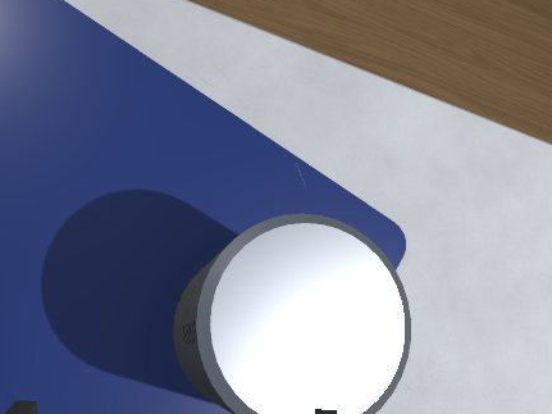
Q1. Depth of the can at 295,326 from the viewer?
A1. 22.1 centimeters

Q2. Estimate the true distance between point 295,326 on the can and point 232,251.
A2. 3.2 centimeters

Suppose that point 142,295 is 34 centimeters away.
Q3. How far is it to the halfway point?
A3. 17 centimeters

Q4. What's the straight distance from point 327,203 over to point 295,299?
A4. 14 centimeters

